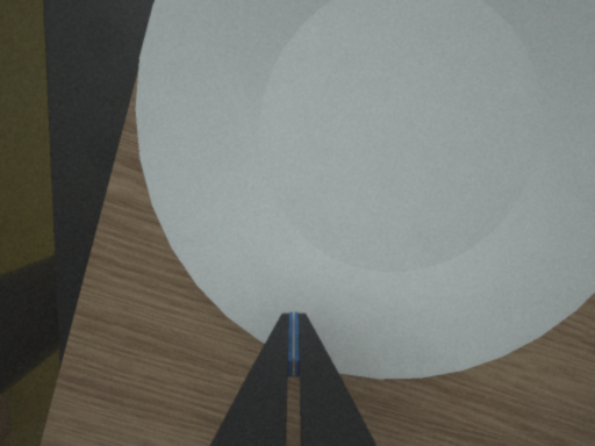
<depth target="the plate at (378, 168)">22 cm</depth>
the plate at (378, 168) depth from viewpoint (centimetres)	22
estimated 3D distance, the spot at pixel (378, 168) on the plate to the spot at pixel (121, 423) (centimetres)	28
